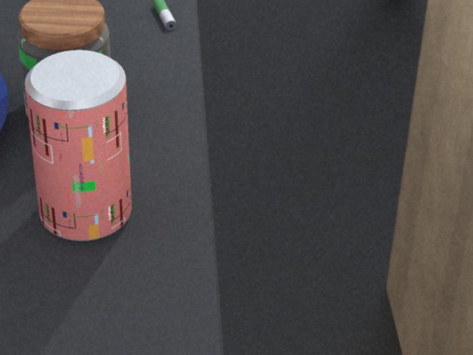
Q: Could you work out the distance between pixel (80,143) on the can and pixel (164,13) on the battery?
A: roughly 30.3 centimeters
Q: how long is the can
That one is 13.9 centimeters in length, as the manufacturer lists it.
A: 13.9 centimeters
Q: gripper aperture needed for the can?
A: roughly 6.7 centimeters
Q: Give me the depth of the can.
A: roughly 73.3 centimeters
